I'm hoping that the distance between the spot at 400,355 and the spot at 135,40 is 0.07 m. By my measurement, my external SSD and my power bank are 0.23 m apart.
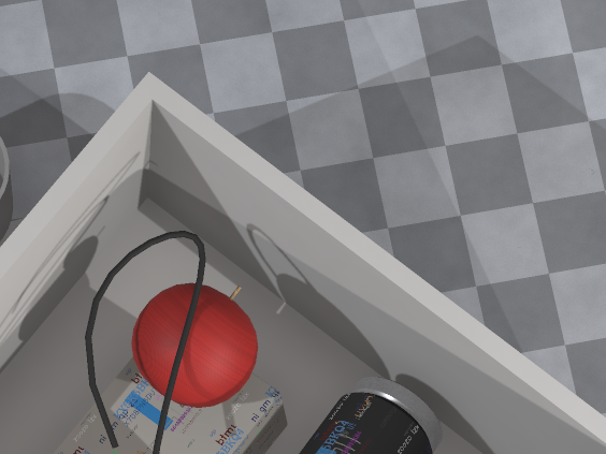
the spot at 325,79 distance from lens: 2.18 m
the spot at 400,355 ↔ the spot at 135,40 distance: 0.32 m
